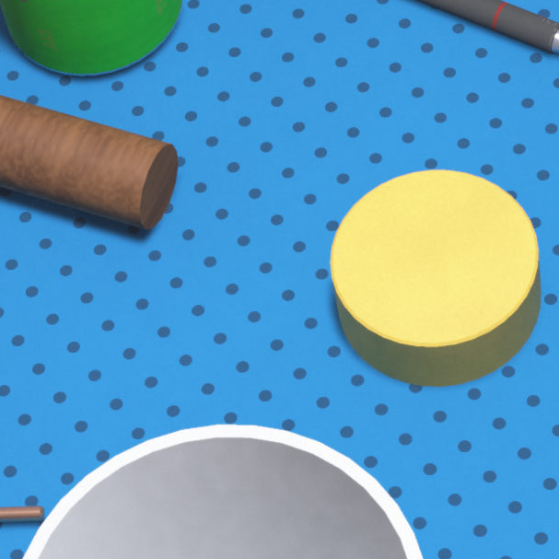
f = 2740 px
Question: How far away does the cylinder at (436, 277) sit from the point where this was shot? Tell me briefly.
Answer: The cylinder at (436, 277) sits about 727 millimeters away.

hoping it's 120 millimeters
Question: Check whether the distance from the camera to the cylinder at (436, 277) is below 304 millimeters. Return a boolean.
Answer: False

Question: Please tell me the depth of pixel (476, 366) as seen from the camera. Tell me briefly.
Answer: 729 millimeters or so.

